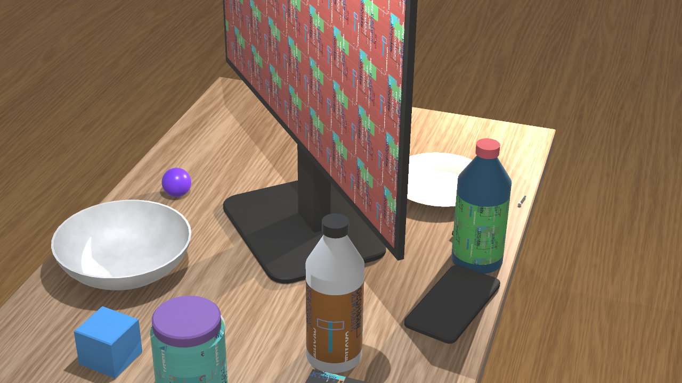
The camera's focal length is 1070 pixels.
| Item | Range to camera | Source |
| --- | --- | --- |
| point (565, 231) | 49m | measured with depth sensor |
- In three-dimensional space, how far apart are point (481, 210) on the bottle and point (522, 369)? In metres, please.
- approx 1.38m
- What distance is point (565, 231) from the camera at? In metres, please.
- I think there's been a mix-up: it looks like 3.16m, not 49m.
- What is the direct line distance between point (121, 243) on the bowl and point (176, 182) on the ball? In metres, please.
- Close to 0.13m.
